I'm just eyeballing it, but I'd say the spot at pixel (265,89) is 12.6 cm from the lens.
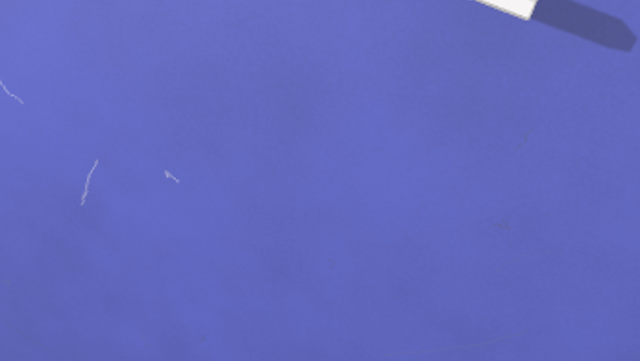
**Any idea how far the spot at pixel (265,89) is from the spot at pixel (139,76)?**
3.2 cm

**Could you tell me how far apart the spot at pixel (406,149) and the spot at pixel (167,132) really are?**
5.9 cm

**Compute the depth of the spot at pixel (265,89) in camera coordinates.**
15.8 cm

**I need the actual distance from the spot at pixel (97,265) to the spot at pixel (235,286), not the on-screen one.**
4.5 cm

